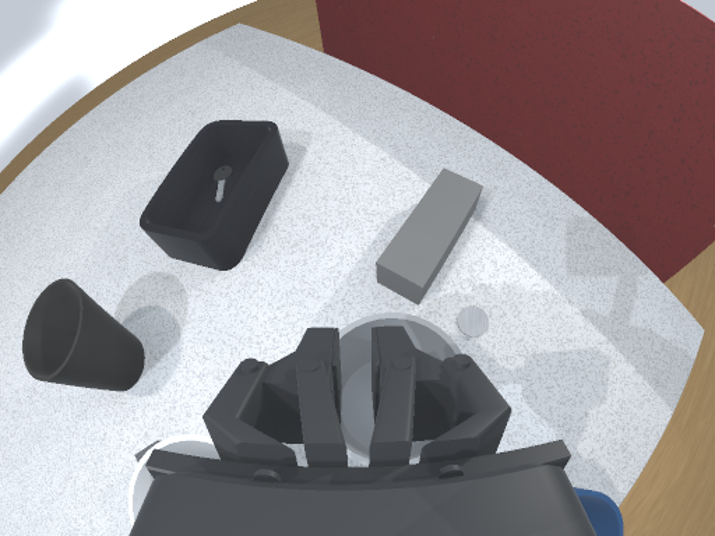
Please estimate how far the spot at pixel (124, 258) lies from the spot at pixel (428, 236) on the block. approx 12.2 in
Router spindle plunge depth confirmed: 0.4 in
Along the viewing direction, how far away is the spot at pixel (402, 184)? Estimated at 12.6 in.
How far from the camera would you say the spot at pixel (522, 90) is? Depth: 18.6 in.
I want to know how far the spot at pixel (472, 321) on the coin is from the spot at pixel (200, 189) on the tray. Estimated: 11.9 in.
